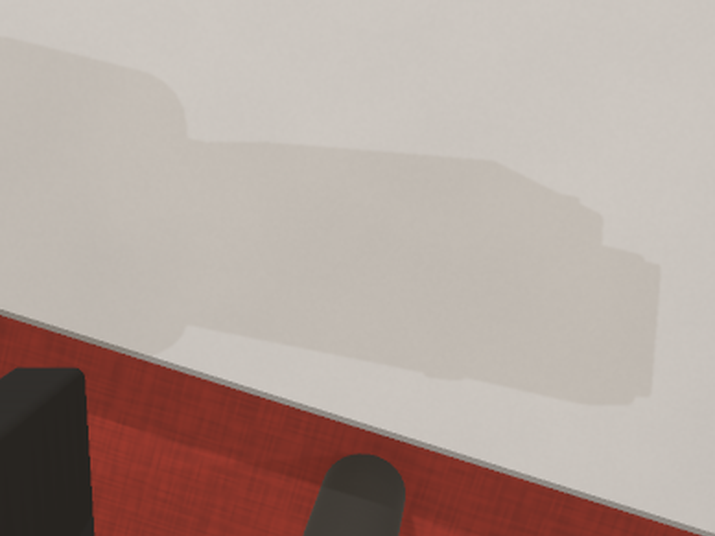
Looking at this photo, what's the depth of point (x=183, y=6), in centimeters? 12.8 cm.
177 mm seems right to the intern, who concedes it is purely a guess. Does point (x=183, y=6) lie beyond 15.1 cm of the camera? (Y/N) N.
